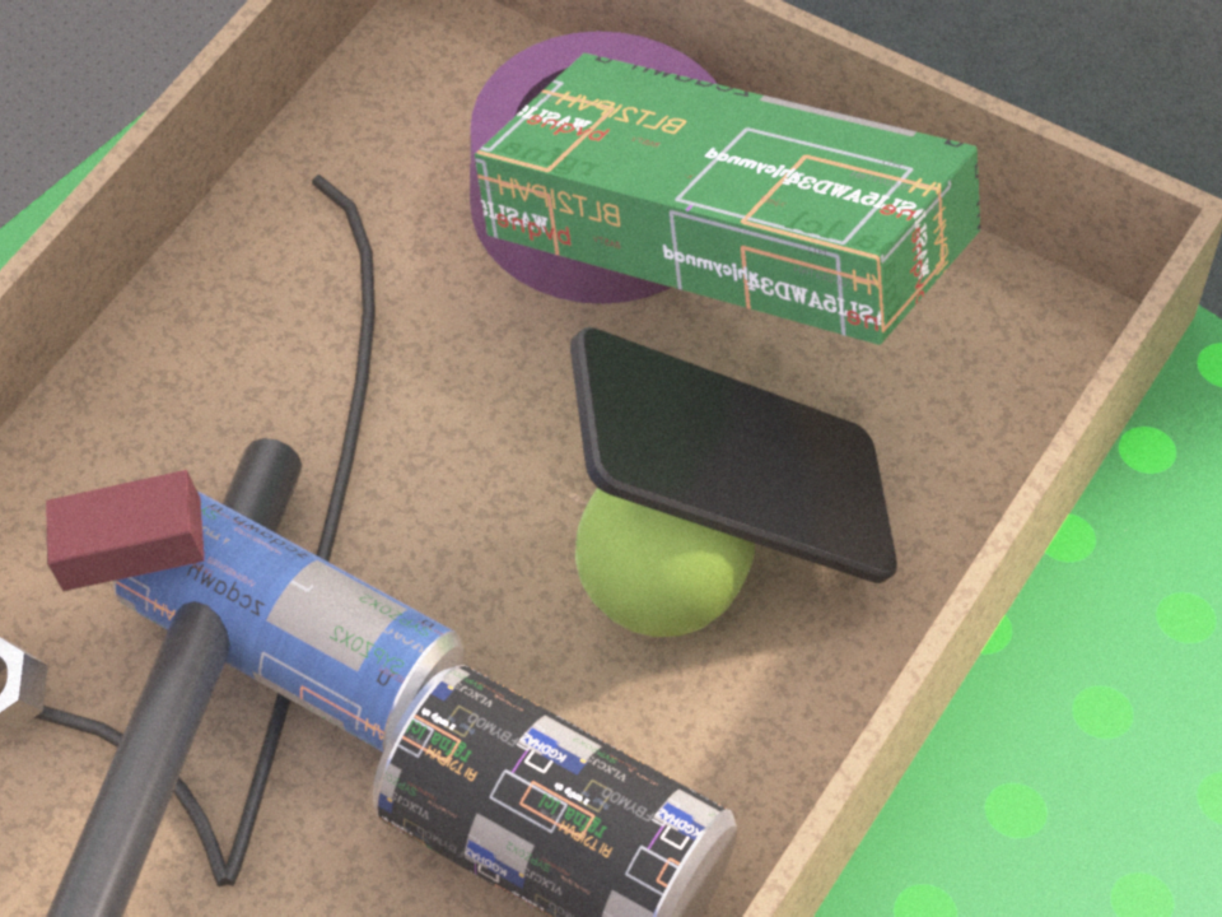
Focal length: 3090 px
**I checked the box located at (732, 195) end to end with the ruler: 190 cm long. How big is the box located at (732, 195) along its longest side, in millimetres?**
About 194 mm, going by the photo. Is 190 cm a typo?

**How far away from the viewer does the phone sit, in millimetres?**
The camera is 1181 mm from the phone.

